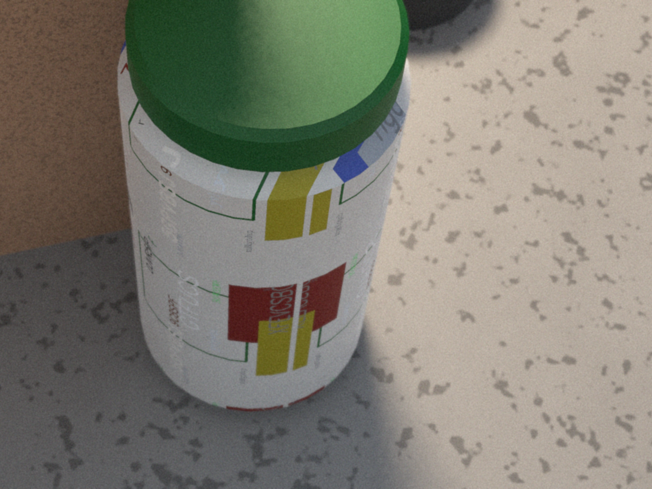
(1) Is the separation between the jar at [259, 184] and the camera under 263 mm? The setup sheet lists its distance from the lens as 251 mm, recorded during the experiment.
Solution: Yep.
